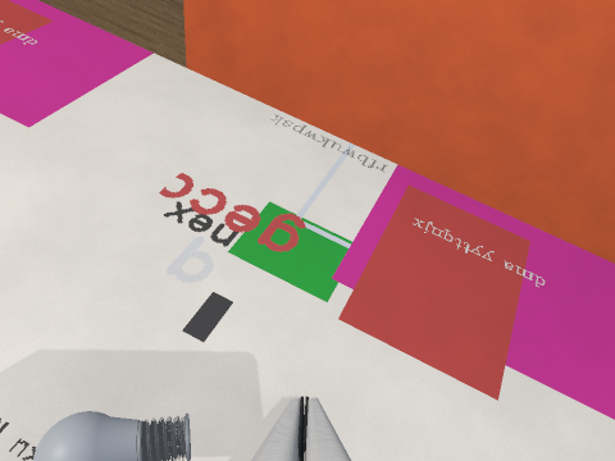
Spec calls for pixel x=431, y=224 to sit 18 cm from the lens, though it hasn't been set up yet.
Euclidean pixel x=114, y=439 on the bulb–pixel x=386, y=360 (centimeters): 9.7
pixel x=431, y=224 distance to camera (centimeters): 23.3
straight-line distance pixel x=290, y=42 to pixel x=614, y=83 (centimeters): 38.3
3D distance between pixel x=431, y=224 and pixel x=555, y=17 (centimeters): 35.8
